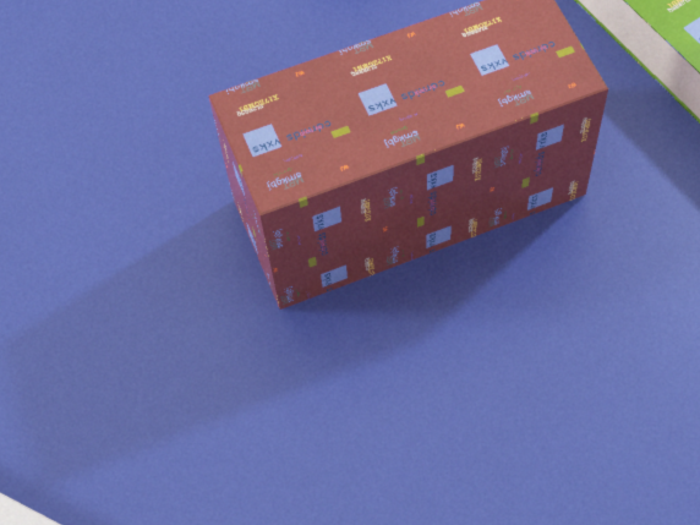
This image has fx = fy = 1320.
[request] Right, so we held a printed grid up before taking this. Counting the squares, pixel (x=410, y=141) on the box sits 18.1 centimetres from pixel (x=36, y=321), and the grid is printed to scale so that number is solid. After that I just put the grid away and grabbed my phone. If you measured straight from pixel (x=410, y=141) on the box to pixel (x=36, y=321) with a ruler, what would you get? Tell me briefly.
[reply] Straight line: 18.1 centimetres.
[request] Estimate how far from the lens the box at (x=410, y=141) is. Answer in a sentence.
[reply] The depth is 50.1 centimetres.
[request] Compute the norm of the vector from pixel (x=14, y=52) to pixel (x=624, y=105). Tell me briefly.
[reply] Straight line: 28.6 centimetres.
